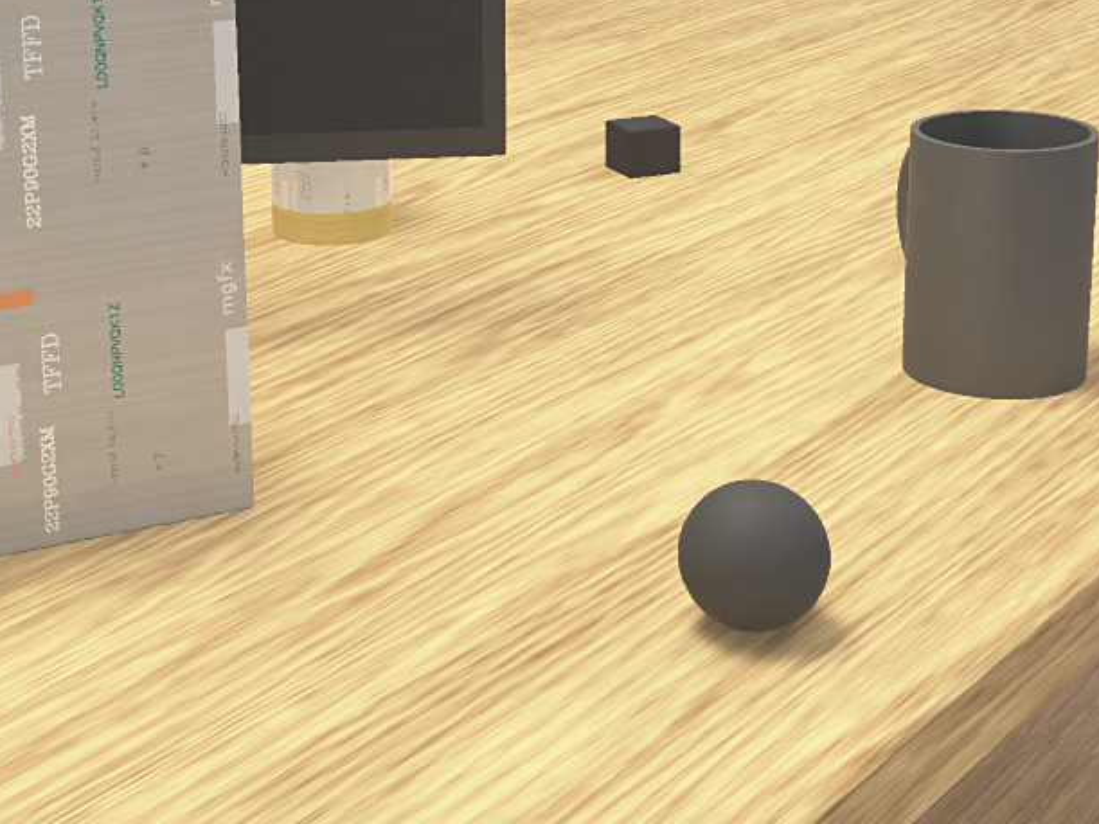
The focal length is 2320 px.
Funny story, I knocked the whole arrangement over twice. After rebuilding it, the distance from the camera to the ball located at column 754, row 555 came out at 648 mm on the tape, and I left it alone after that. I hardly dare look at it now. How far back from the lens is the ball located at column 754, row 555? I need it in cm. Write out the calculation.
Depth = 64.8 cm (as stated)
There's nothing to calculate: the depth is 64.8 cm.
